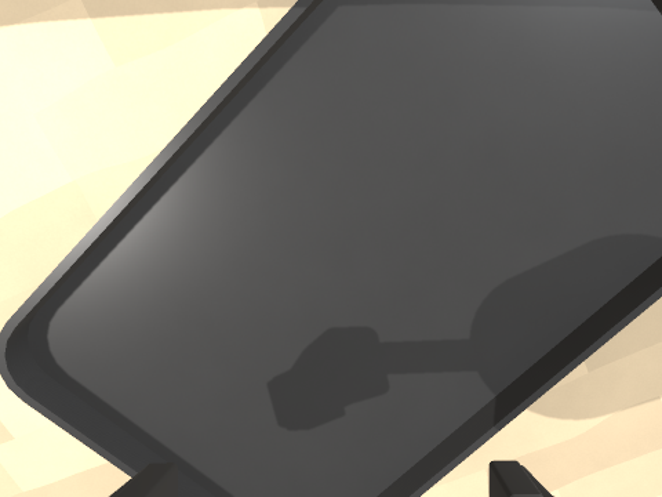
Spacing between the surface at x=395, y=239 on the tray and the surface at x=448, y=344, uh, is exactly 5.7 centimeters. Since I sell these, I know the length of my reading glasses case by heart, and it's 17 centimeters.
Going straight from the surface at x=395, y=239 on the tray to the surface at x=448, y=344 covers 5.7 centimeters.
